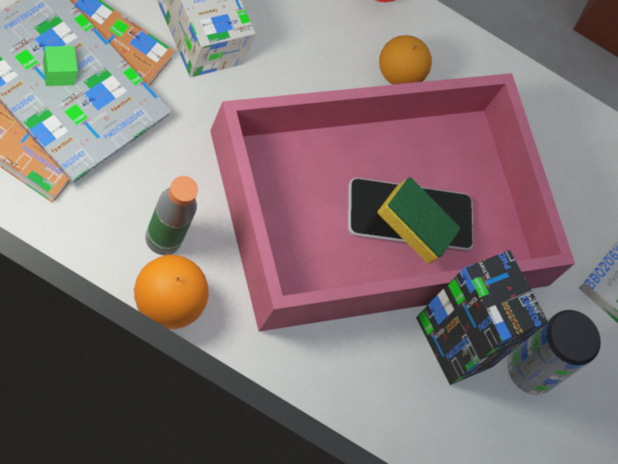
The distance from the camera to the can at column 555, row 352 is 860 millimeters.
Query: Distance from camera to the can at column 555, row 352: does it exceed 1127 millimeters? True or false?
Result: false
